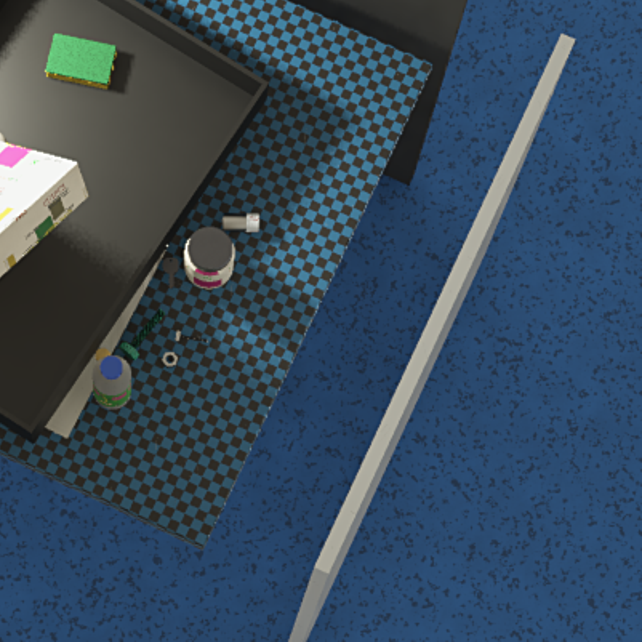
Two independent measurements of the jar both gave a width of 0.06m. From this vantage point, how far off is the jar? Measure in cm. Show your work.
True span ~ 6.0 cm, as given
Endpoints: (186, 254), (232, 259)
Span in the image = sqrt((232 - 186)**2 + (259 - 254)**2) = 46 px
Focal length ~ 2920 px
Distance from the camera = focal length * true span / span in the image = 2920 * 6.0 / 46 = 380.9 cm
